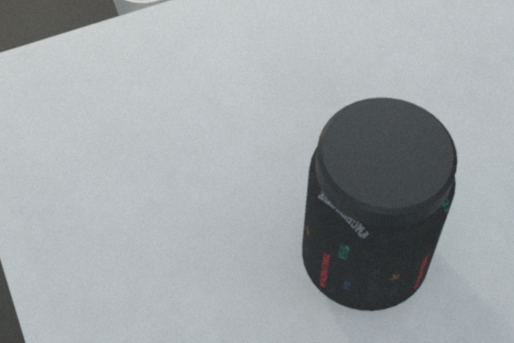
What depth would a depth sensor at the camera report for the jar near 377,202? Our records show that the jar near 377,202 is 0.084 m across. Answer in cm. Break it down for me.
True size = 8.4 cm (given)
Edges: (307, 181), (443, 226)
Size in pixels = sqrt((443 - 307)^2 + (226 - 181)^2) = 143 px
Focal length: about 920 px
Depth = focal length * true size / size in pixels = 920 * 8.4 / 143 = 54.0 cm
